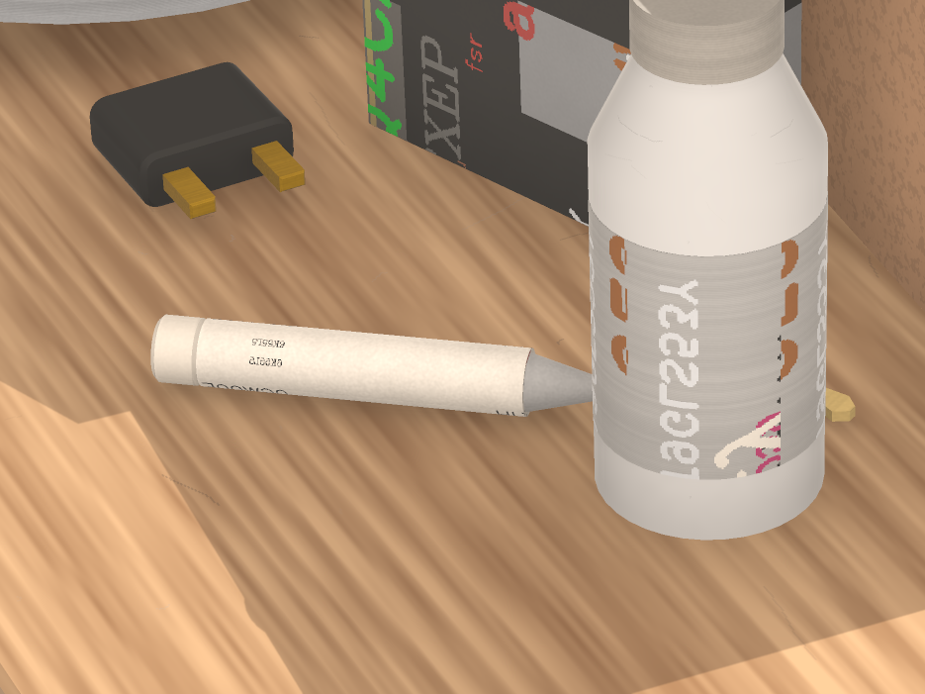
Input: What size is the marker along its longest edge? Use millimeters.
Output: 94
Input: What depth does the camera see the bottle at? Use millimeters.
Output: 888
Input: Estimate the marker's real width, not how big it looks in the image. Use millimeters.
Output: 14
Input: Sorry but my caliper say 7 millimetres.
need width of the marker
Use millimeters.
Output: 7
